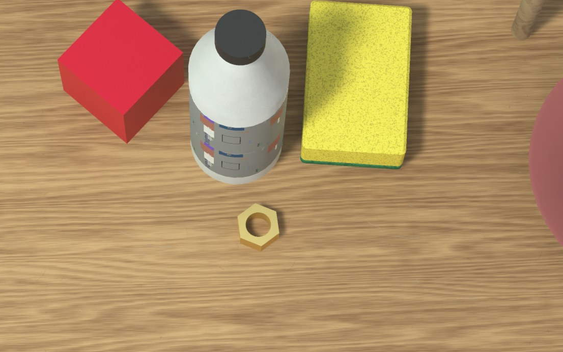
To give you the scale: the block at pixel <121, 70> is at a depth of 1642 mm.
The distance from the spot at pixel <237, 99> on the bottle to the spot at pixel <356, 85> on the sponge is 188 mm.
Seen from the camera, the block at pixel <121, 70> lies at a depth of 1642 mm.
